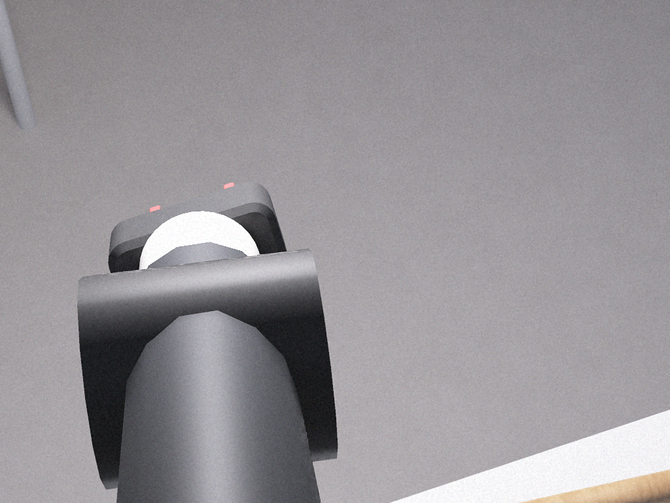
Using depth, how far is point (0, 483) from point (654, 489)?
~45 inches
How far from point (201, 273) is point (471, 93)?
~70.3 inches
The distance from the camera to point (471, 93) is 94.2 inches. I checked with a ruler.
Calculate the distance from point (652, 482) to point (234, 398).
~24.8 inches
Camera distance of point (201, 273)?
~25.4 inches
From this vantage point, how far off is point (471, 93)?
94.2 inches
